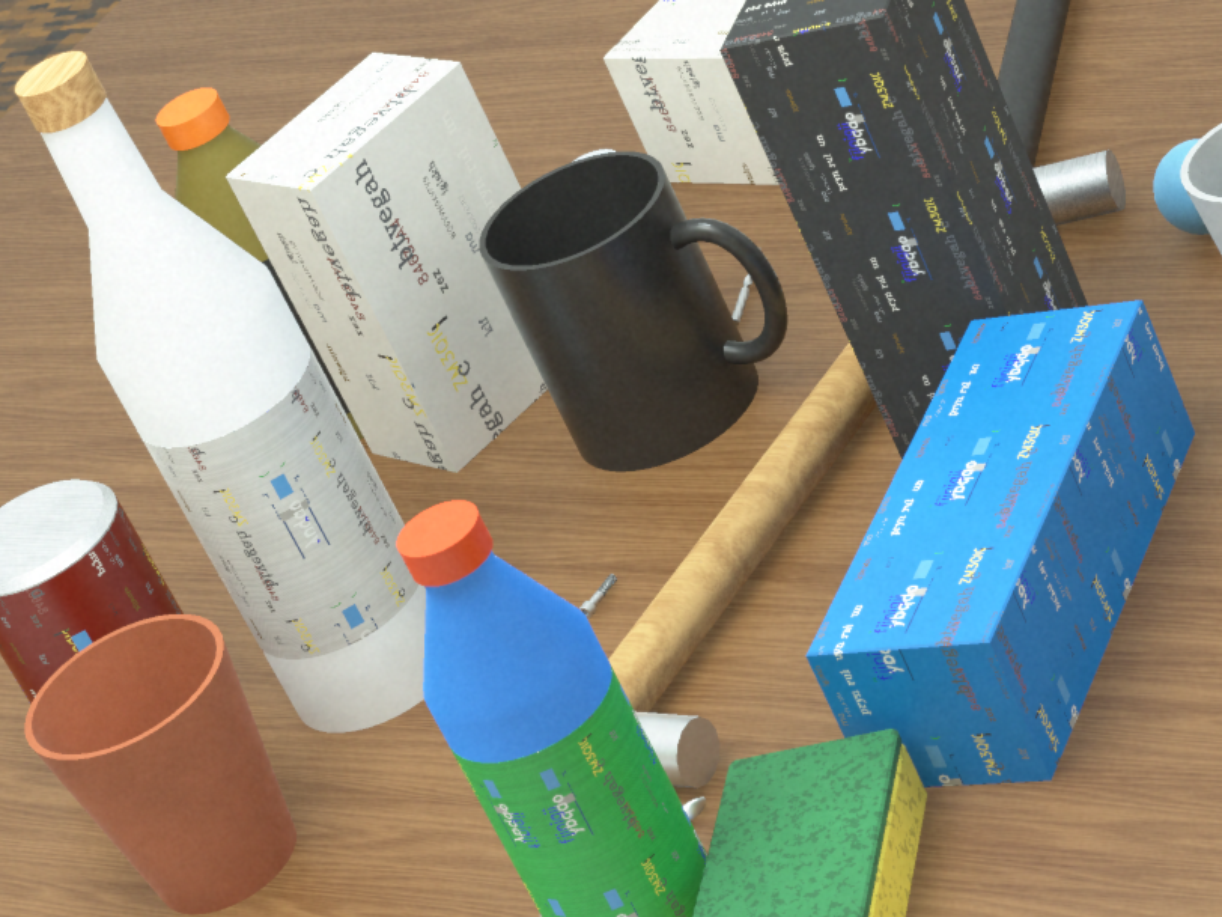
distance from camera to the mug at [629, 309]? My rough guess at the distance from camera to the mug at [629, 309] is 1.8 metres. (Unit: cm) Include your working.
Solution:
Real span: about 10.9 cm
Edges: (531, 356), (755, 245)
Span in the image = sqrt((755 - 531)^2 + (356 - 245)^2) = 250 px
Focal length: about 3970 px
Depth = focal length * real span / span in the image = 3970 * 10.9 / 250 = 173.1 cm
